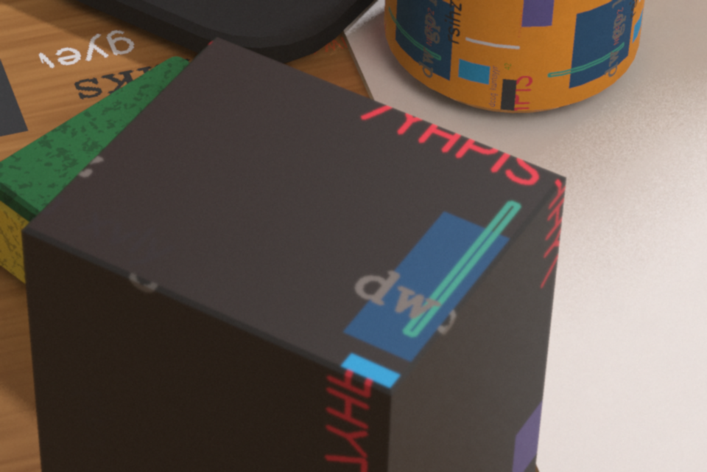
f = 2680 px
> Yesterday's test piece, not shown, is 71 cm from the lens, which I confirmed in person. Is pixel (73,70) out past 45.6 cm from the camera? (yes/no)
yes
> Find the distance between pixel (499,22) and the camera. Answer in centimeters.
67.3 cm
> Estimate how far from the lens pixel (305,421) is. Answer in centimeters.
46.2 cm
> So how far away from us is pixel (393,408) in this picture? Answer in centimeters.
44.9 cm
